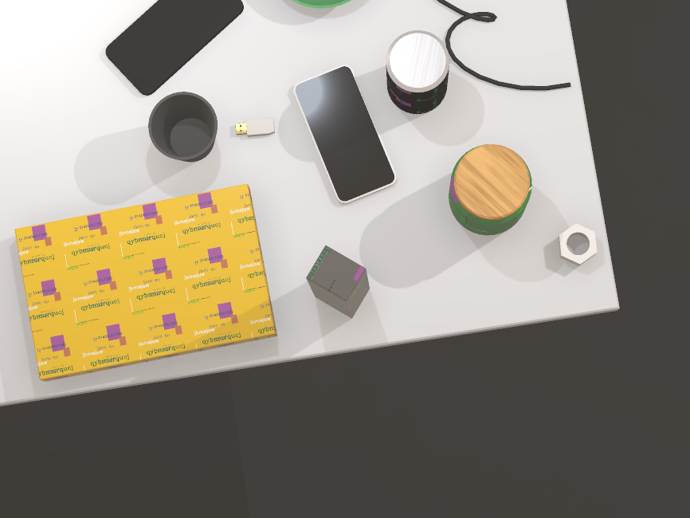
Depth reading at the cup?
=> 2.03m.
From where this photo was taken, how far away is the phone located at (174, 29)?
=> 2.04m.
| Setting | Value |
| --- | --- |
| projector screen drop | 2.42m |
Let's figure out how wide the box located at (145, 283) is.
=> 0.17m.
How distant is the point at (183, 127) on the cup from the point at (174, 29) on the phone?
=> 0.11m.
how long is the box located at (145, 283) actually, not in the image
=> 0.26m.
